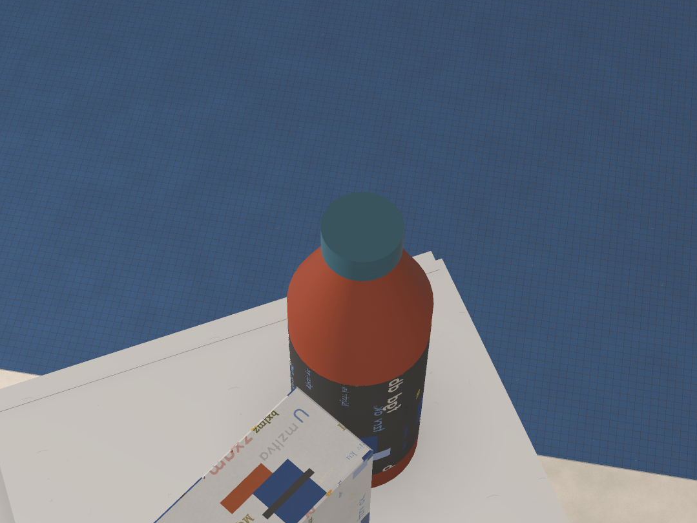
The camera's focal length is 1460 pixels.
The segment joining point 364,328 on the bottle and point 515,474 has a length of 15.3 centimetres.
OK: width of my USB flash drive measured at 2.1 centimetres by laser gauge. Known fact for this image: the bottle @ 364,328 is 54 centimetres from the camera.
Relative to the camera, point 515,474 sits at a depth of 65.6 centimetres.
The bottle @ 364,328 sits 54 centimetres from the camera.
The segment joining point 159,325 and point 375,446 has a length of 175.4 centimetres.
